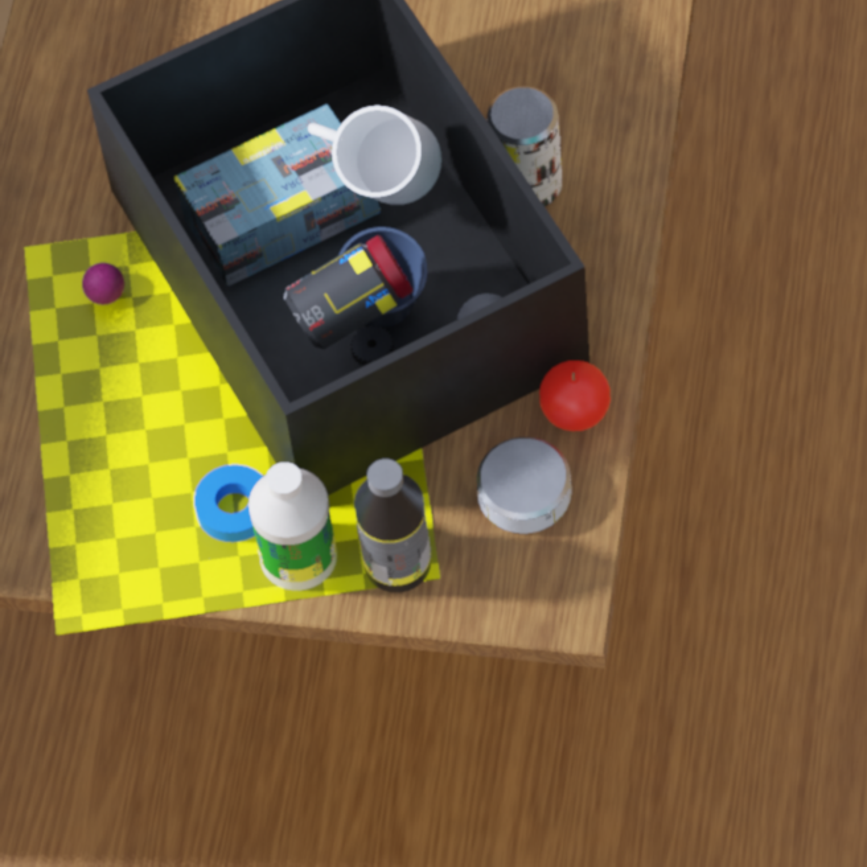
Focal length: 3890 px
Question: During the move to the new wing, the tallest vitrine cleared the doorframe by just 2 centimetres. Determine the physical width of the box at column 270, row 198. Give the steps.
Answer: Distance ≈ 363.9 cm
Opposite edges: (194, 235), (333, 167)
Apparent span = √((333 − 194)² + (235 − 167)²) = 155 px
True span = distance × apparent span ÷ focal length = 363.9 × 155 ÷ 3890 = 14.5 cm
